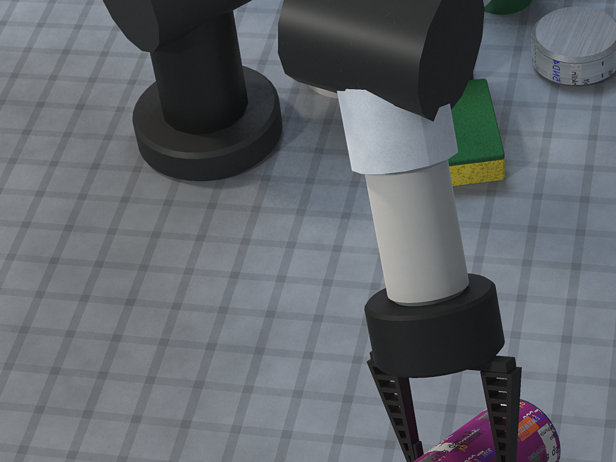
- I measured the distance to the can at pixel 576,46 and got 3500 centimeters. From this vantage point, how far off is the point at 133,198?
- about 150 centimeters
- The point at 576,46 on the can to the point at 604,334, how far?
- about 33 centimeters
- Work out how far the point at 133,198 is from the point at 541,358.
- about 41 centimeters
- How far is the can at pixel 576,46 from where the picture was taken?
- About 153 centimeters, going by the photo. Is 3500 centimeters a typo?
